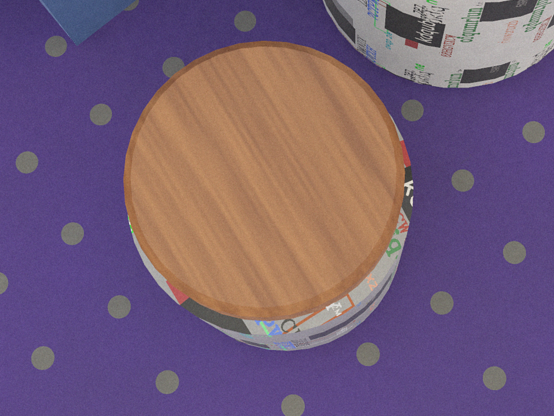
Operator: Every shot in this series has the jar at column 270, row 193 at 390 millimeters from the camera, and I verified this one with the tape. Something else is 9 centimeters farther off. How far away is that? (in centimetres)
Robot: That comes to 48 centimeters.
